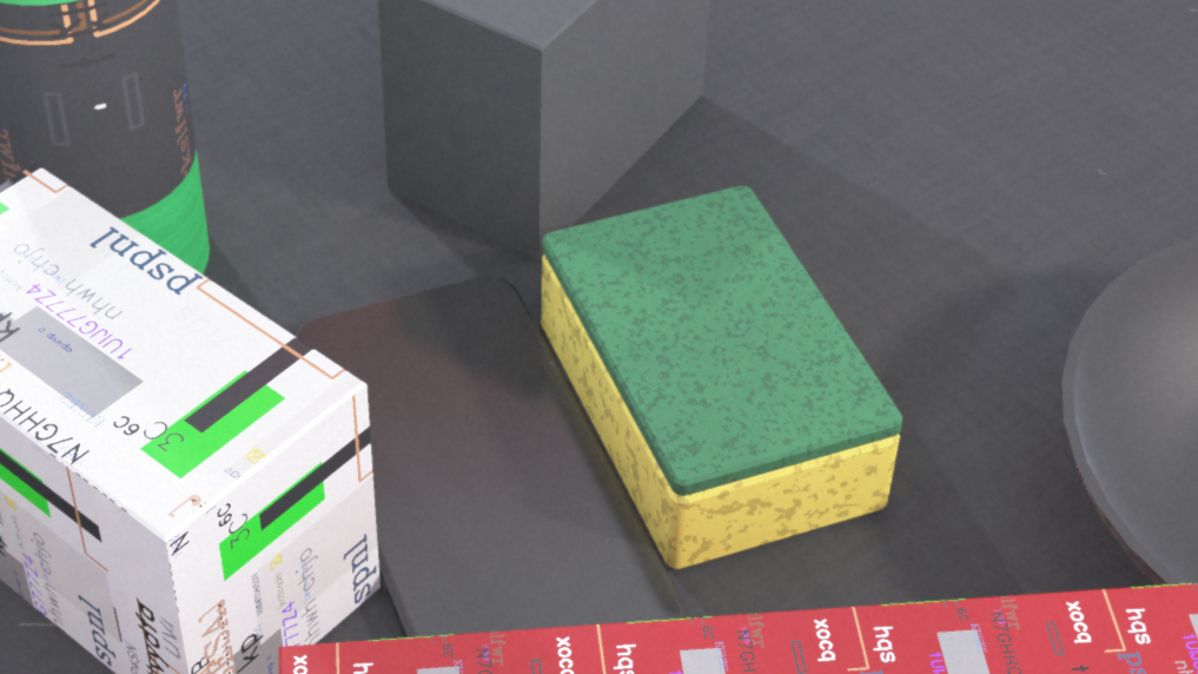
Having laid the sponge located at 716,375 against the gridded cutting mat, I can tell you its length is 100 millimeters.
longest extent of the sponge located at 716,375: 100 millimeters.
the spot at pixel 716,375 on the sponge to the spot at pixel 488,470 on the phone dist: 64 millimeters.
